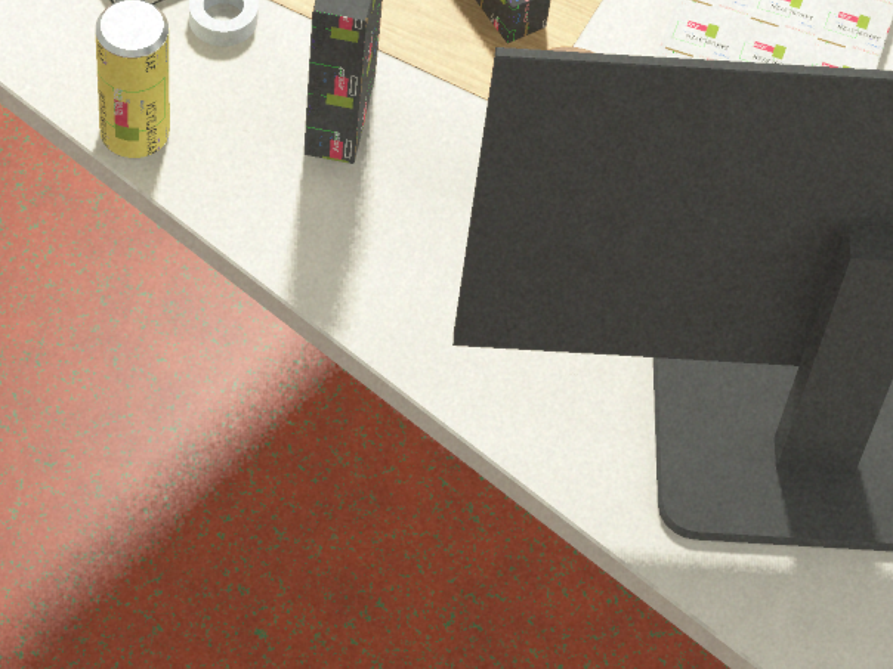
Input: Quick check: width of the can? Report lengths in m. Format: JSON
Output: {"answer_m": 0.05}
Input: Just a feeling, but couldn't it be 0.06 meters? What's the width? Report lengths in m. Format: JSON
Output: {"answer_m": 0.05}
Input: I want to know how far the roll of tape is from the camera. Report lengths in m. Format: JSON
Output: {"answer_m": 2.12}
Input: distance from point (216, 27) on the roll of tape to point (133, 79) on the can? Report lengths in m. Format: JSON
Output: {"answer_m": 0.15}
